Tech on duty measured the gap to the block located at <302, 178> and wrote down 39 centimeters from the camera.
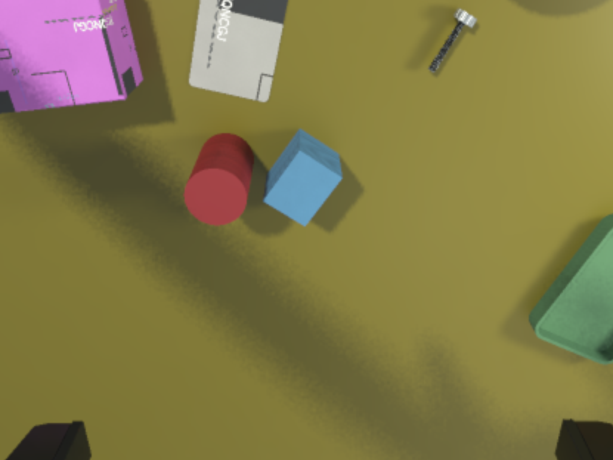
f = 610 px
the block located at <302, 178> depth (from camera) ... 39 centimeters.
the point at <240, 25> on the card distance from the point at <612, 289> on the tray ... 34.8 centimeters.
